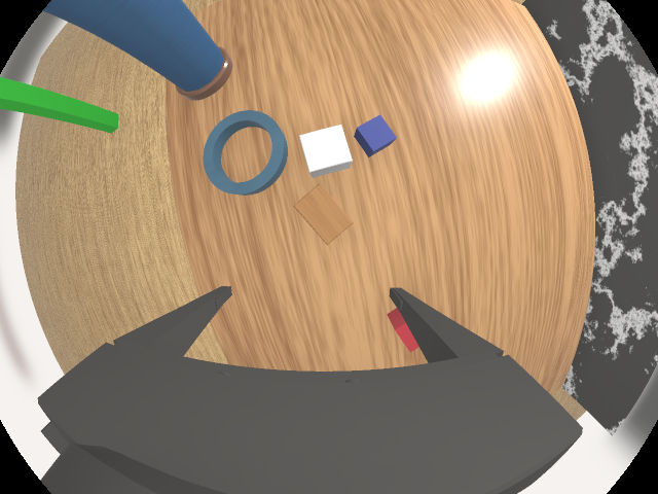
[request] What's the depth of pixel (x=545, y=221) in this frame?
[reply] The depth is 26.9 centimeters.
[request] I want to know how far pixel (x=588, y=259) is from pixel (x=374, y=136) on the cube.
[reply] It's about 55.7 centimeters.
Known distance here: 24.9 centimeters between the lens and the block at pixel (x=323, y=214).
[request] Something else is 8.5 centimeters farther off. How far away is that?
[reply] That comes to 33.4 centimeters.
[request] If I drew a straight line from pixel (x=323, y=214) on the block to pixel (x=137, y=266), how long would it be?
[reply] It comes to 145 centimeters.
